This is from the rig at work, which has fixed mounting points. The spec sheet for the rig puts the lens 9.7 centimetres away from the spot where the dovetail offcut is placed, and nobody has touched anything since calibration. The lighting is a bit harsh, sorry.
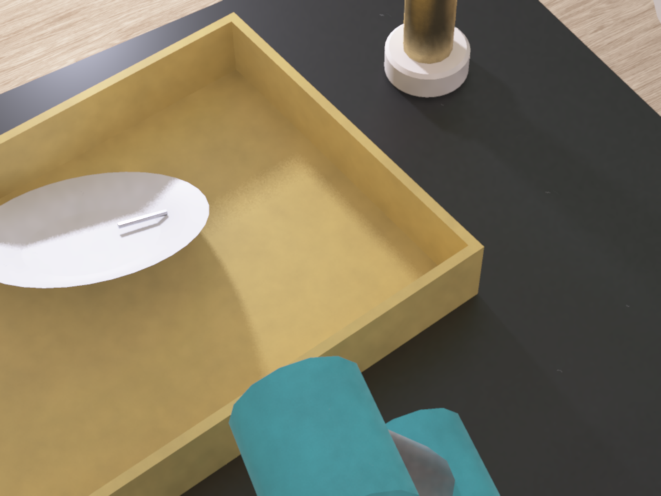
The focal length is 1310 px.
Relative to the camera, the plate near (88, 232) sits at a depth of 128.2 centimetres.
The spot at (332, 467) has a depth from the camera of 82 centimetres.
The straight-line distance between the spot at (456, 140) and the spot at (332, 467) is 63.2 centimetres.
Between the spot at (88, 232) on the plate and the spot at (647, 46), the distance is 148.6 centimetres.
